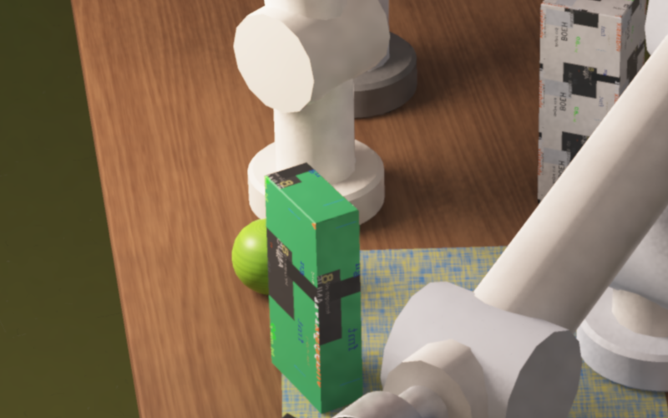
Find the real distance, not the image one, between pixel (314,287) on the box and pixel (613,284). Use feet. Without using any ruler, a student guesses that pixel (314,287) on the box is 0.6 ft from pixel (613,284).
approx 0.8 ft
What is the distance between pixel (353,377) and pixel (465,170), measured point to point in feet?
Just about 1.2 ft.
